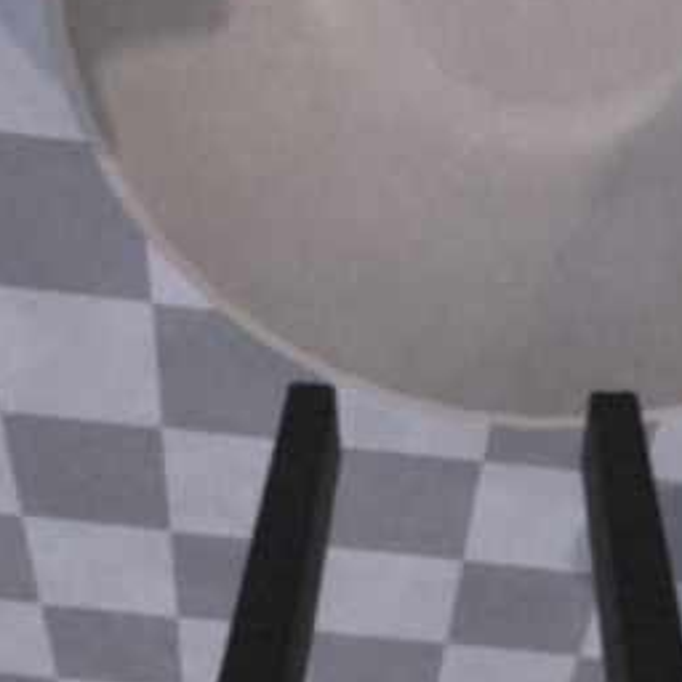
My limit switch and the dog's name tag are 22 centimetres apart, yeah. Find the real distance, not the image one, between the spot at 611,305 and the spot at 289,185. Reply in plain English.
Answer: 7.1 centimetres
